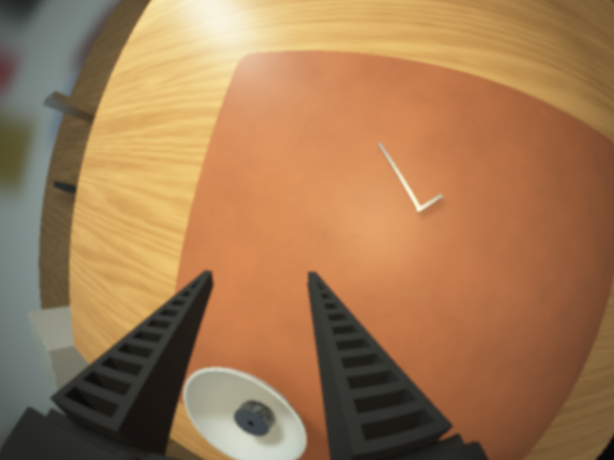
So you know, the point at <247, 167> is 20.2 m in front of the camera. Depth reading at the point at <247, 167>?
I think there's been a mix-up: it looks like 20.2 cm, not 20.2 m.
